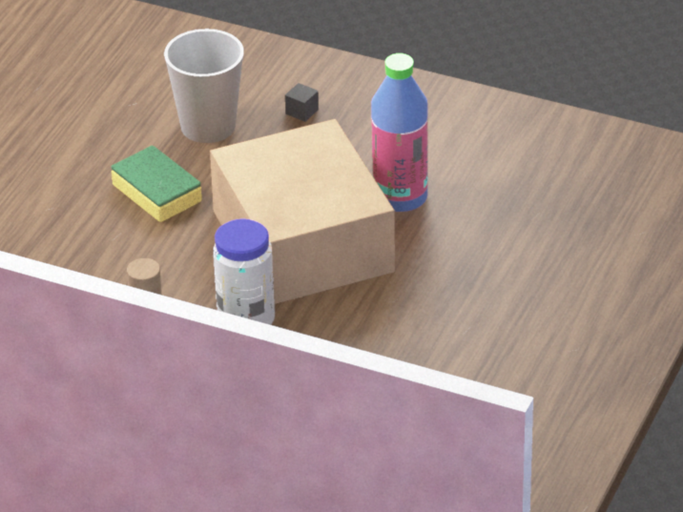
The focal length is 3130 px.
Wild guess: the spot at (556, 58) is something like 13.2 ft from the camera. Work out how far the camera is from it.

16.1 ft

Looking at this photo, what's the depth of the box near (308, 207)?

11.1 ft

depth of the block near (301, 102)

11.9 ft

